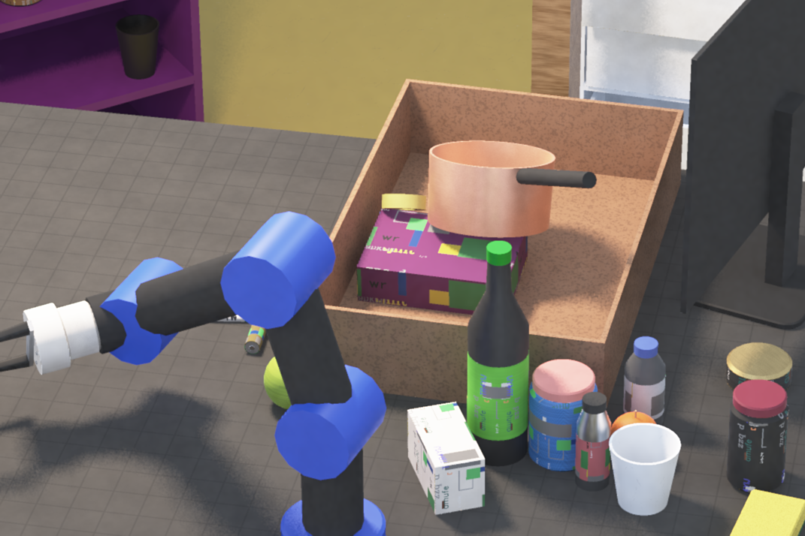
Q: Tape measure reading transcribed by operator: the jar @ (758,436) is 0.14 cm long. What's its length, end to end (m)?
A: About 0.14 m, going by the photo. Is 0.14 cm a typo?
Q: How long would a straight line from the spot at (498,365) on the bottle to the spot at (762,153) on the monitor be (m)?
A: approximately 0.52 m
